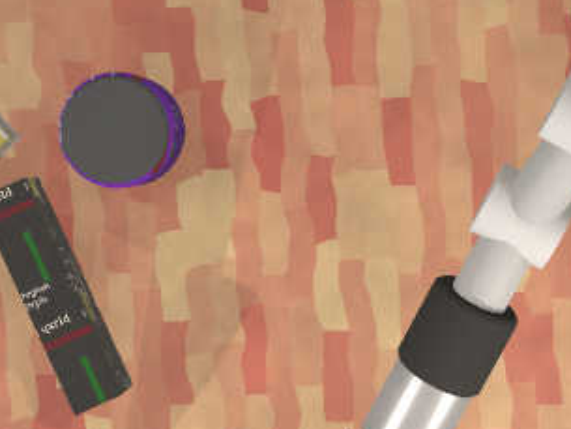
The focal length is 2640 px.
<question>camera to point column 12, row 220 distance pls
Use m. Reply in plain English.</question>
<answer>The z-distance from the camera to point column 12, row 220 is 2.06 metres.</answer>
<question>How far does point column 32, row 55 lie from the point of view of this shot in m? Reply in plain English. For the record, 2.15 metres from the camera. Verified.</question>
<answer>Measured from the camera, point column 32, row 55 is 2.15 metres away.</answer>
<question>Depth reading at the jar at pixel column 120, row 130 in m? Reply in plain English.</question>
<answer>In camera coordinates, the jar at pixel column 120, row 130 has a depth of 2.01 metres.</answer>
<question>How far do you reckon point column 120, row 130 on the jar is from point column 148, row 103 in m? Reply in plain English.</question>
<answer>The segment joining point column 120, row 130 on the jar and point column 148, row 103 has a length of 0.03 metres.</answer>
